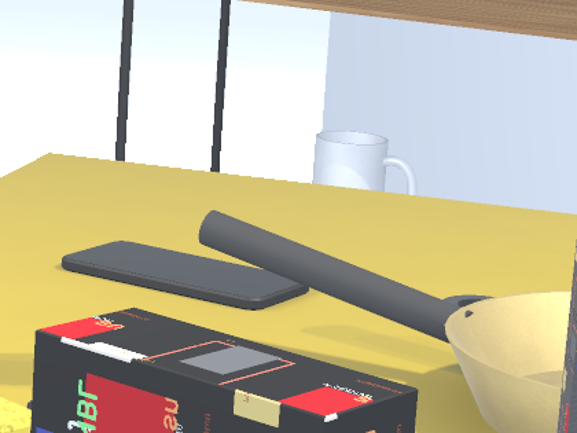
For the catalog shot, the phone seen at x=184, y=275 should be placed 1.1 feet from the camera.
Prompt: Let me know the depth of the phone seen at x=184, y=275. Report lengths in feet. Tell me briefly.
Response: Depth: 4.9 feet.

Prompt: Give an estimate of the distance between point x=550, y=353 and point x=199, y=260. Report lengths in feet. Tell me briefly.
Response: Roughly 0.9 feet.

